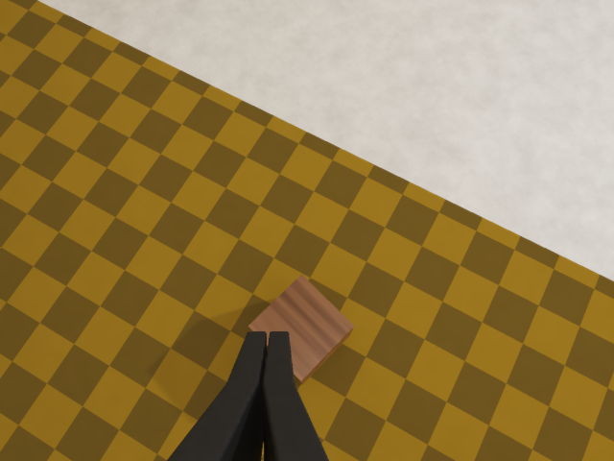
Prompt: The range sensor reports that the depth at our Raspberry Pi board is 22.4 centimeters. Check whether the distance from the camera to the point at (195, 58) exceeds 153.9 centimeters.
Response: No.

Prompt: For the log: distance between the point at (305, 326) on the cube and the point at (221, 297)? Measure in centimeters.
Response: 5.4 centimeters.

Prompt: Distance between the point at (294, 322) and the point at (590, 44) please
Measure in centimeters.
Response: 141.7 centimeters.

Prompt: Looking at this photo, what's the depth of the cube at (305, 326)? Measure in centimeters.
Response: 21.1 centimeters.

